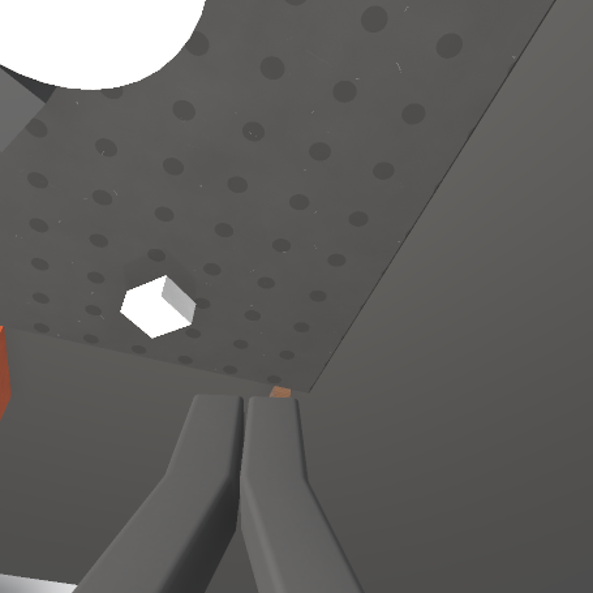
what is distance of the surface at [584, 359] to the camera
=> The camera is 1806mm from the surface at [584, 359].
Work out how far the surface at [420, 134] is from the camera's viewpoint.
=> Looks like 384mm.
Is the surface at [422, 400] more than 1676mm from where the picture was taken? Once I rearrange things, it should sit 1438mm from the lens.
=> Yep
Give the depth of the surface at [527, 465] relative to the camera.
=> It's about 2355mm away.
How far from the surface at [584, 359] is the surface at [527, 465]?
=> Just about 735mm.
